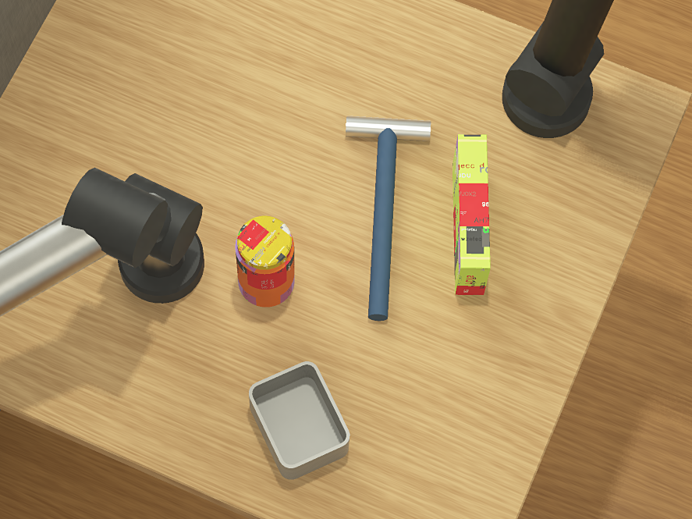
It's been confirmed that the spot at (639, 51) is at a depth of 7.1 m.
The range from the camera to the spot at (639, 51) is 7.1 m.
